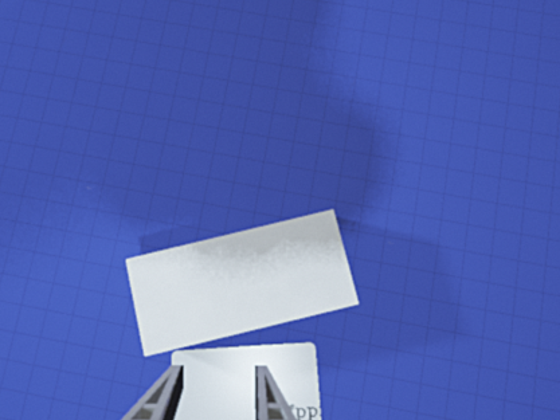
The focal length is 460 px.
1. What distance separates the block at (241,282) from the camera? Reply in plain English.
Along the camera's viewing axis, the block at (241,282) is 249 millimetres out.
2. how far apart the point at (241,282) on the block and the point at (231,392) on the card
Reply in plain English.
The point at (241,282) on the block and the point at (231,392) on the card are 76 millimetres apart.
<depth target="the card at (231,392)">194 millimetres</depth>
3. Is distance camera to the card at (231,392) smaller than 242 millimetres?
Yes
